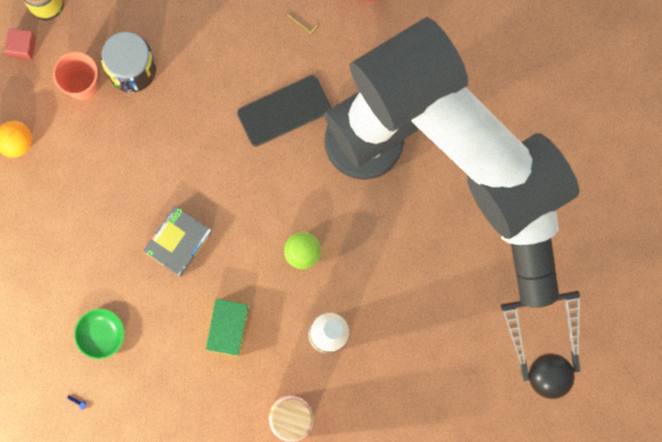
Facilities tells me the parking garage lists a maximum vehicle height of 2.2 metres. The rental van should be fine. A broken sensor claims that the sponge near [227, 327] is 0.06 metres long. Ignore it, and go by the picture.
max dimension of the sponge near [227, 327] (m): 0.09
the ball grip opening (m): 0.06
